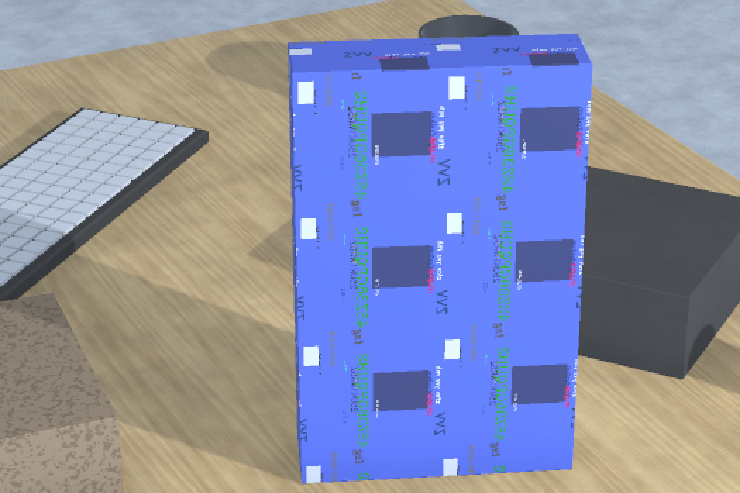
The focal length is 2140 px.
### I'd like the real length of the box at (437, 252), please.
Maybe 0.3m.

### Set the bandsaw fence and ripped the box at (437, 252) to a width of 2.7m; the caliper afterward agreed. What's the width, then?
I think there's been a mix-up: it looks like 0.19m, not 2.7m.

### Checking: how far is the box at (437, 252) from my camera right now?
The box at (437, 252) sits about 1.37m away.

